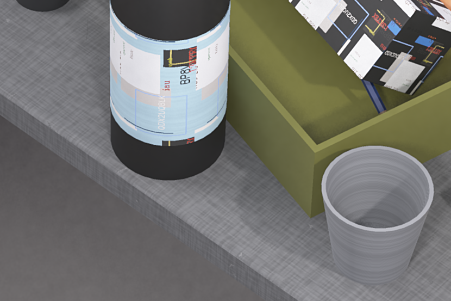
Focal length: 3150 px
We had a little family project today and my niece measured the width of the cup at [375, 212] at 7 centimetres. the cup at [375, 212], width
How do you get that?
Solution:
Physical size ≈ 7.0 cm (from the question)
Answer: 7.0 cm
